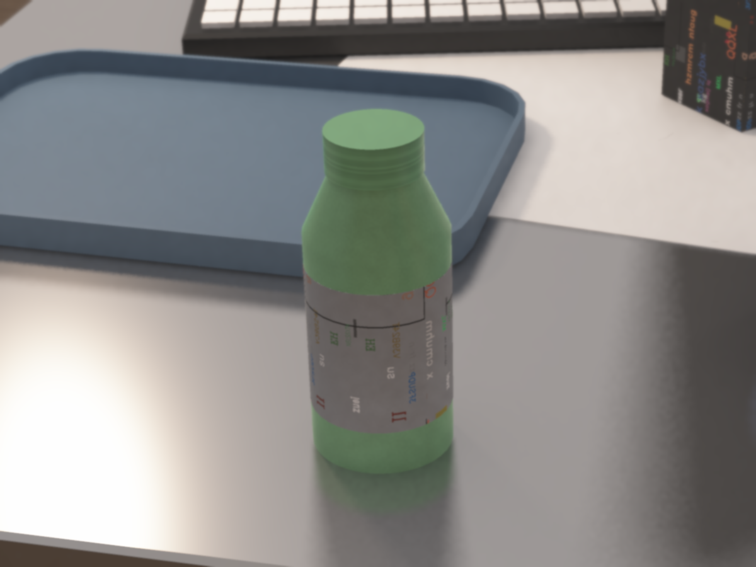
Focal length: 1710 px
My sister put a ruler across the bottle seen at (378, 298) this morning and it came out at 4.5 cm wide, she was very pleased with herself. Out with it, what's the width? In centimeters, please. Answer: 4.5 cm
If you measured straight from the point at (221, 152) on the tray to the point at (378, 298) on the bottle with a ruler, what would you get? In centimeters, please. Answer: 26.1 cm
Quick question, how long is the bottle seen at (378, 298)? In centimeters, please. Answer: 11.4 cm
